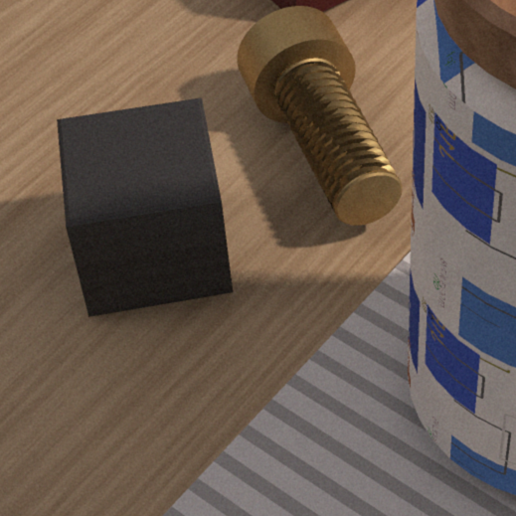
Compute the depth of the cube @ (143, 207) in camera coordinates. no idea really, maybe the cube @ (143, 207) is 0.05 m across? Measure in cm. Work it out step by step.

Real span ≈ 3.7 cm
Opposite edges: (65, 219), (220, 195)
Span in the image = √((220 - 65)² + (219 - 195)²) = 157 px
Focal length ≈ 1380 px
Distance = focal length × real span / span in the image = 1380 × 3.7 / 157 = 32.5 cm
